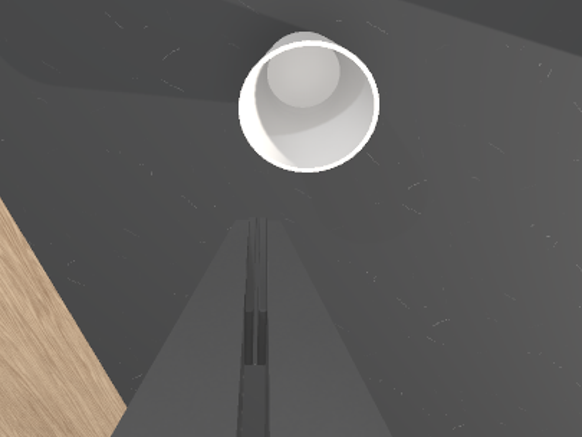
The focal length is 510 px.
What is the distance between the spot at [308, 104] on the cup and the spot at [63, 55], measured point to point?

0.191 meters

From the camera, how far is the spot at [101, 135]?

0.406 meters

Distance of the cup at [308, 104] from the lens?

0.392 meters

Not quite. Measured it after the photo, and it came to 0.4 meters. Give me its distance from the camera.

0.4 meters

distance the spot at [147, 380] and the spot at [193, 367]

0.007 meters

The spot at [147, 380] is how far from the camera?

0.079 meters

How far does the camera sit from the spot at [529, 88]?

0.402 meters

